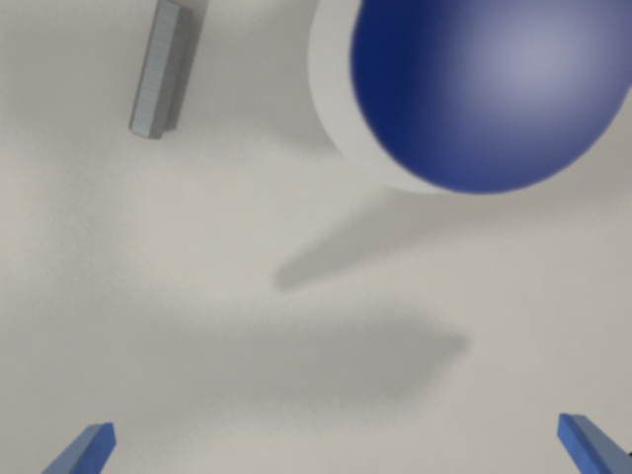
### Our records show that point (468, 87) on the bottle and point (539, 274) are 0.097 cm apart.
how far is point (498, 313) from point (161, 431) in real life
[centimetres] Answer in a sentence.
They're about 12.1 cm apart.

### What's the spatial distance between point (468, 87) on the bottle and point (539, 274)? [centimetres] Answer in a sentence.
0.097 cm can't be right. It looks like about 11.9 cm.

